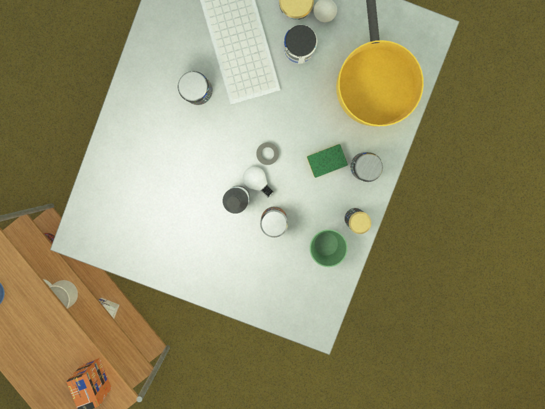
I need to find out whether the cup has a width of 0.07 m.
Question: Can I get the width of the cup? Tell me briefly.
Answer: It measures about 0.09 m.

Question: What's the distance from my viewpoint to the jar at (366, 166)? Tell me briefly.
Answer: The jar at (366, 166) sits about 1.98 m away.

